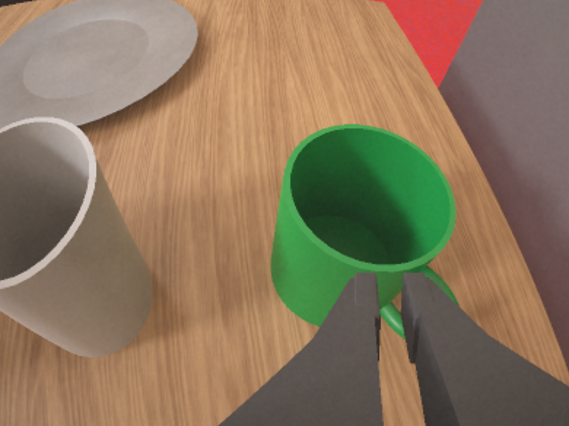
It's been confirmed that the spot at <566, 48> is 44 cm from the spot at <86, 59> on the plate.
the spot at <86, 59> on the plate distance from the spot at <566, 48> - 44 cm
